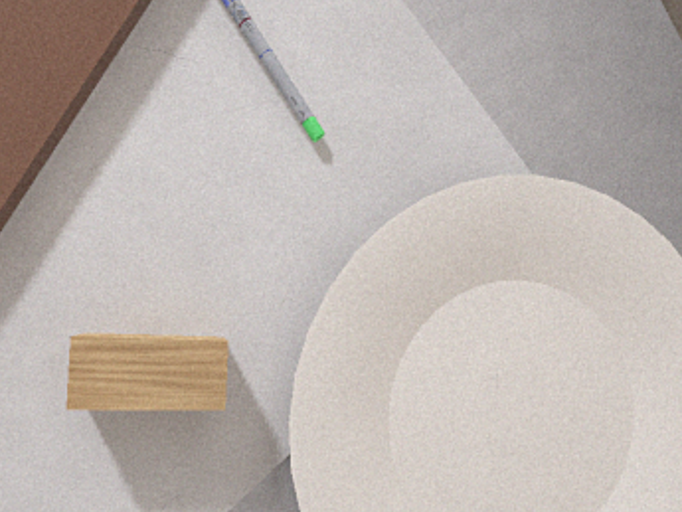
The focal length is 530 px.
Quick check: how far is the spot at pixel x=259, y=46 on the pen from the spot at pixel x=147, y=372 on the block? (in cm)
approximately 16.1 centimeters

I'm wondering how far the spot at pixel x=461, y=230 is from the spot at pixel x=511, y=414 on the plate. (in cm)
approximately 10 centimeters

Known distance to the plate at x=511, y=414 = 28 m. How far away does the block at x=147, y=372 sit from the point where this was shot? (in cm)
approximately 20.5 centimeters

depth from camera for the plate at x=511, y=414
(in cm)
It looks closer to 28.1 centimeters, so I'd double-check that 28 m.

